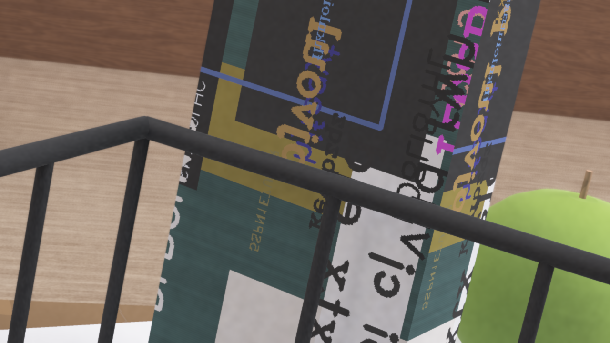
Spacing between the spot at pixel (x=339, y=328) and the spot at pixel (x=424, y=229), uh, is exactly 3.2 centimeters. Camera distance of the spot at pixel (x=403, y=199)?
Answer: 29 centimeters
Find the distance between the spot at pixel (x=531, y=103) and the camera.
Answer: 373.1 centimeters
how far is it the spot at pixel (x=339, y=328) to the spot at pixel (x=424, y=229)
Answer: 3.2 centimeters
